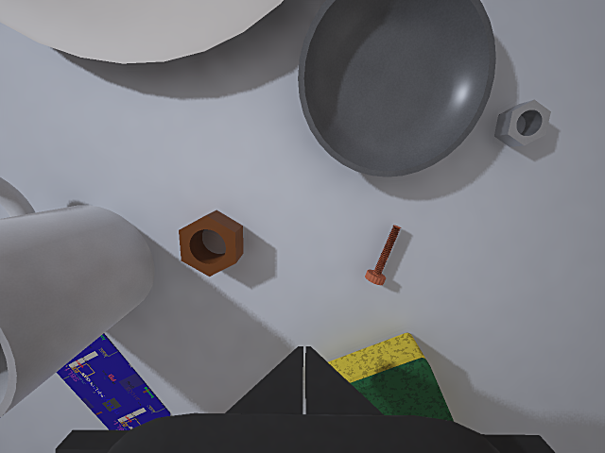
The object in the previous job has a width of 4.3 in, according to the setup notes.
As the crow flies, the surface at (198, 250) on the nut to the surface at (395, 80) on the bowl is 5.7 in.
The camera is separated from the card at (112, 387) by 7.4 in.
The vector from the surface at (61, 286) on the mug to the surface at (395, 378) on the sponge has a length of 6.8 in.
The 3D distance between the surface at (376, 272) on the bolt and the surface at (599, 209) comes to 5.4 in.
